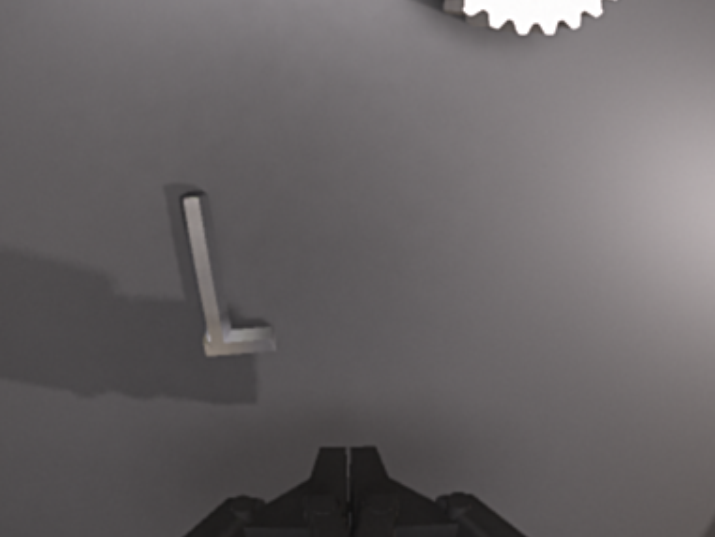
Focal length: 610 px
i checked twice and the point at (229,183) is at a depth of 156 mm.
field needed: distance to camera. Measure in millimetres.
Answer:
156
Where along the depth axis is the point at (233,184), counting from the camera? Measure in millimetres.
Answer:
156
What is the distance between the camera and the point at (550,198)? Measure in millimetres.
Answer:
164
